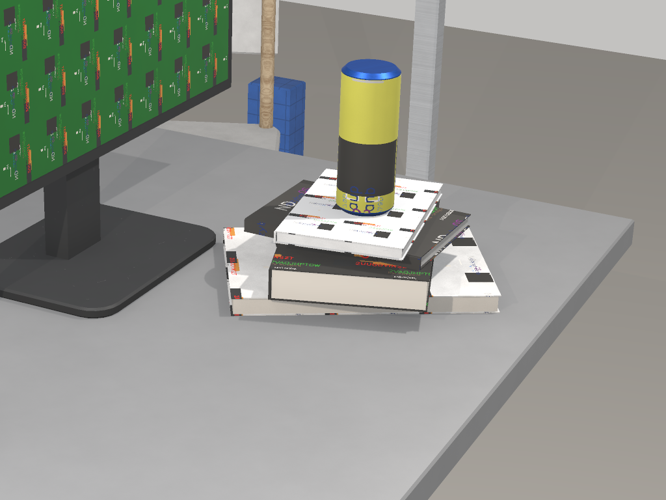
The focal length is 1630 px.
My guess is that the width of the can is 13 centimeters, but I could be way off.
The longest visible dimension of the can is 14 centimeters.
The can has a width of 5 centimeters.
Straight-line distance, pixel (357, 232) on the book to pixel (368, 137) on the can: 8 centimeters.
